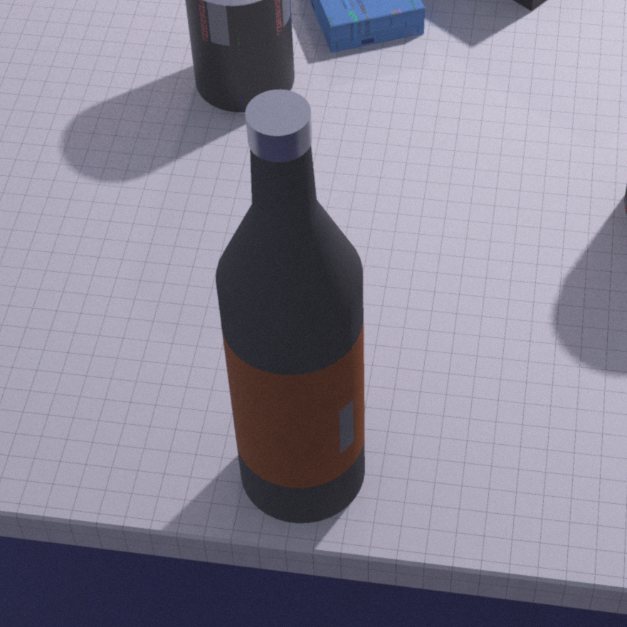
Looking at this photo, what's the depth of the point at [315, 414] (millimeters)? 822 mm
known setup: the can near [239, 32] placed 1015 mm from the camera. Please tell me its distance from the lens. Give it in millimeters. 1015 mm
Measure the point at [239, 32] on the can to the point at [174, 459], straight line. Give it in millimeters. 297 mm
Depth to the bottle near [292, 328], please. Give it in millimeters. 730 mm
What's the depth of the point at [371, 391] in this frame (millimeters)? 927 mm
